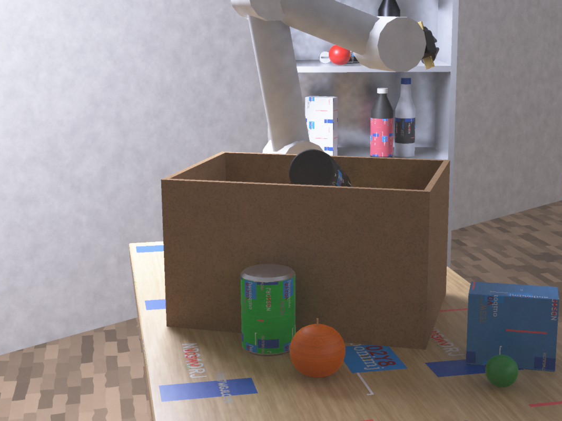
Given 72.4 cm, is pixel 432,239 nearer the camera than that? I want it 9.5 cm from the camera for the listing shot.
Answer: no
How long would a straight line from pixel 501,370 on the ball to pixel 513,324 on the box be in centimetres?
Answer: roughly 8.7 cm
